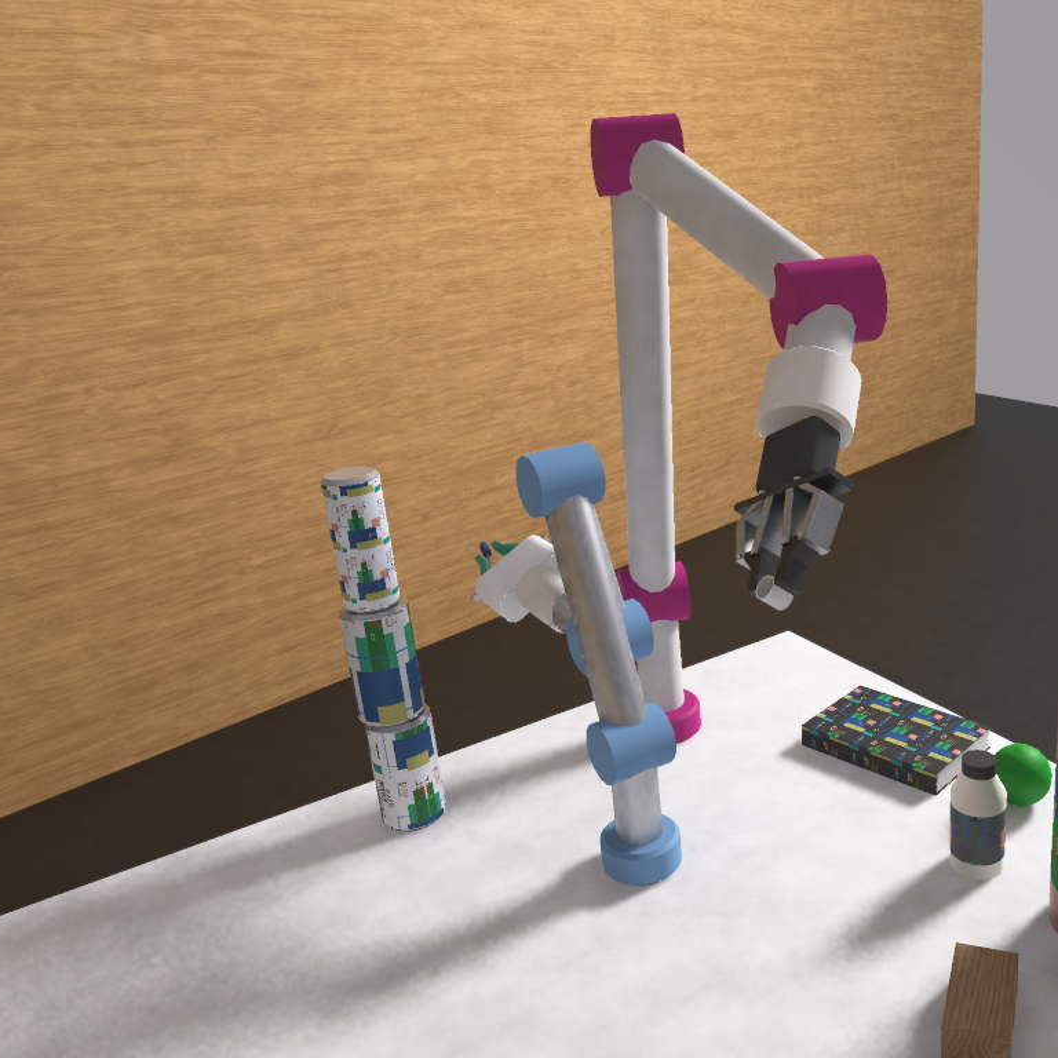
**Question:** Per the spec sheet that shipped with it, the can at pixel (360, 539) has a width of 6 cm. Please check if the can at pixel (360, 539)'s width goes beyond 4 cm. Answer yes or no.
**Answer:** yes

